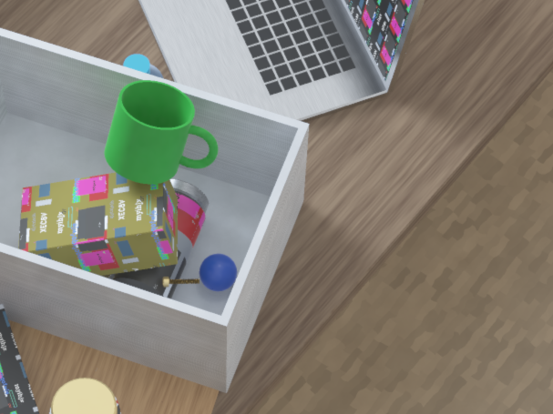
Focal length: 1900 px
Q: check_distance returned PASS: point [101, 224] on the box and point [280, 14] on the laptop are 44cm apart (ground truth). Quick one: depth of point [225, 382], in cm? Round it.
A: 213cm
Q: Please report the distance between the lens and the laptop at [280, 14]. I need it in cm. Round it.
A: 240cm
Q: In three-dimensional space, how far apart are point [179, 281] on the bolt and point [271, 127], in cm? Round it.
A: 20cm
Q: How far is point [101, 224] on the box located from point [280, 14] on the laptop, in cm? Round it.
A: 44cm
